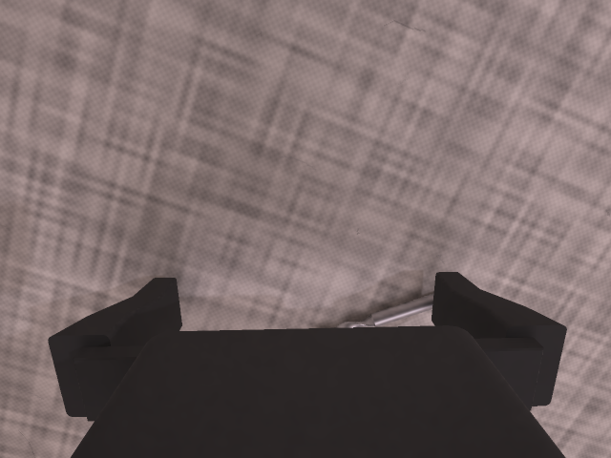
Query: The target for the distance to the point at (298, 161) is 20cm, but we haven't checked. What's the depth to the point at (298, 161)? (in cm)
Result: Maybe 14.8cm.
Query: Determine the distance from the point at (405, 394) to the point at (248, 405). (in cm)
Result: My estimate is 3.1cm.
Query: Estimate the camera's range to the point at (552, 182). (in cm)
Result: Close to 15.5cm.
